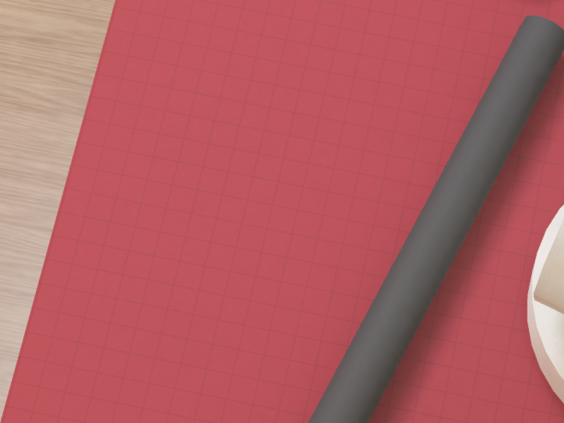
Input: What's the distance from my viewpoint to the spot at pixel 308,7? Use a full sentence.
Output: The spot at pixel 308,7 is at a depth of 1.178 m.
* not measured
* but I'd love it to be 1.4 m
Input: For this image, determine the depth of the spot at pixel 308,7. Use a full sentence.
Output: The range from the camera to the spot at pixel 308,7 is 1.178 m.
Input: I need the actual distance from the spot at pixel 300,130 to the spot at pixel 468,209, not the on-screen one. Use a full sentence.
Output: The distance from the spot at pixel 300,130 to the spot at pixel 468,209 is 0.097 m.
